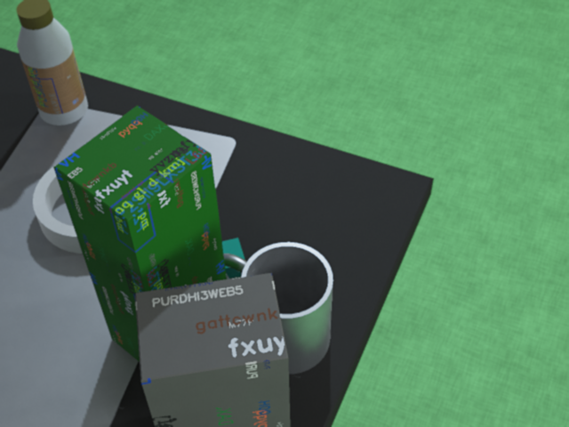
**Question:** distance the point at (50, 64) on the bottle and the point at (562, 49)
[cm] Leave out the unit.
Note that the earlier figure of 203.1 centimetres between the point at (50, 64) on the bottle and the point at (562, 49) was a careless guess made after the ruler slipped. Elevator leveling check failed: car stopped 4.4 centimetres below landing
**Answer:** 140.9

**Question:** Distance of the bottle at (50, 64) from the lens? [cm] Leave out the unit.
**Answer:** 78

